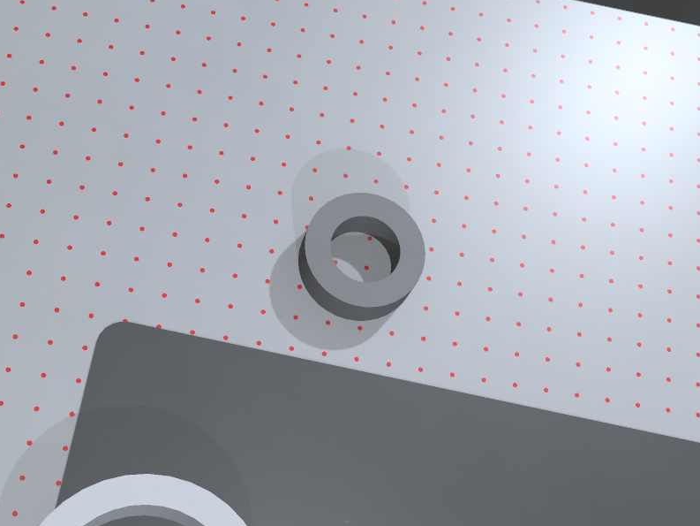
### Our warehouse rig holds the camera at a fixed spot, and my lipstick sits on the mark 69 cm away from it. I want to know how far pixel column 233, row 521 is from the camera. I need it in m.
0.519 meters

